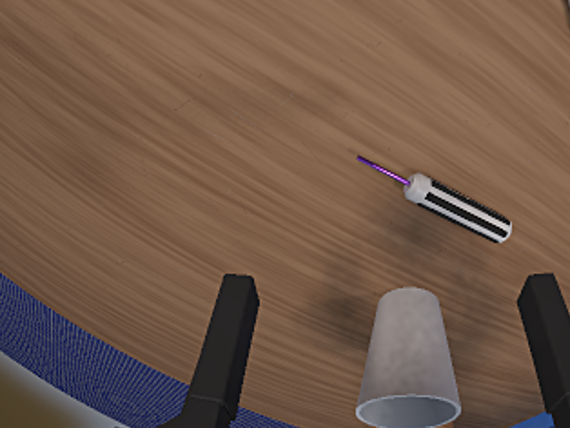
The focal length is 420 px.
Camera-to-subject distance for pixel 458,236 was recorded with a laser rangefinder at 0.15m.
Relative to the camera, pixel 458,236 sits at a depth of 0.15m.
